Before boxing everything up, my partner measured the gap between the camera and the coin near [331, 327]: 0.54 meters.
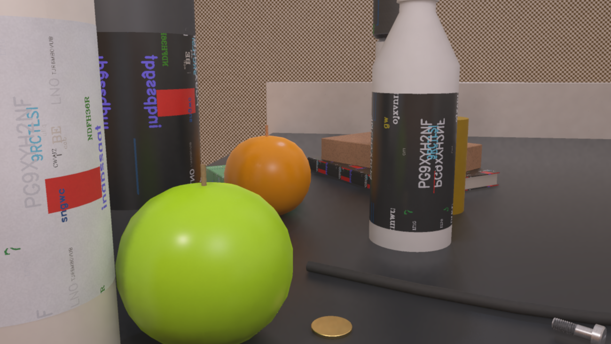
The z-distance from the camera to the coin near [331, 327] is 0.54 meters.
